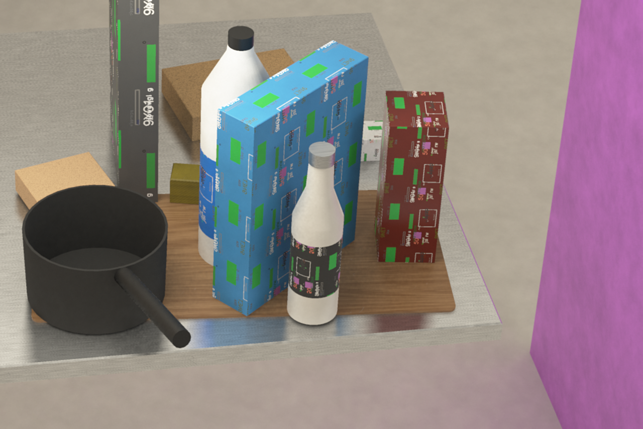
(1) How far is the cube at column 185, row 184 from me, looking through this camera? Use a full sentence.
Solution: Relative to the camera, the cube at column 185, row 184 sits at a depth of 2.58m.
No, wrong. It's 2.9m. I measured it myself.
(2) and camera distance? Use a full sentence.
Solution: Seen from the camera, the cube at column 185, row 184 lies at a depth of 2.9m.
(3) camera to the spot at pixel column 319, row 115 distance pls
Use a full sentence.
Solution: The z-distance from the camera to the spot at pixel column 319, row 115 is 2.66m.
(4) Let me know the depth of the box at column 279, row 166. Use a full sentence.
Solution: Measured from the camera, the box at column 279, row 166 is 2.63m away.
